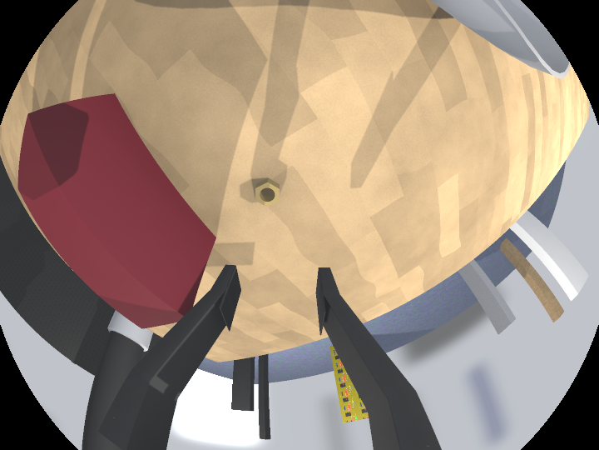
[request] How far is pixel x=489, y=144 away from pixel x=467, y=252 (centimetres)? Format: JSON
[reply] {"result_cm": 12.4}
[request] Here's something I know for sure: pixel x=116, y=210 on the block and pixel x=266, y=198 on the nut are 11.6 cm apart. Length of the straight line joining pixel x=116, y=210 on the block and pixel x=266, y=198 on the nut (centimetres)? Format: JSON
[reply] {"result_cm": 11.6}
